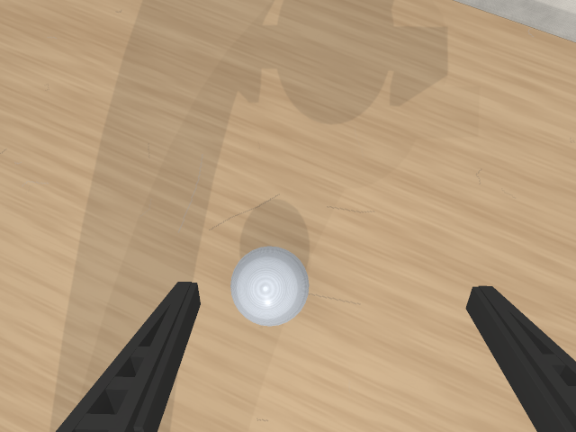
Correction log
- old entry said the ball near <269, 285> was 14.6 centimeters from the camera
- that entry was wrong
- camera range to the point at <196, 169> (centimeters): 20.4
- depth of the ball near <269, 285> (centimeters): 15.6
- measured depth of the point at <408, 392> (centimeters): 18.4
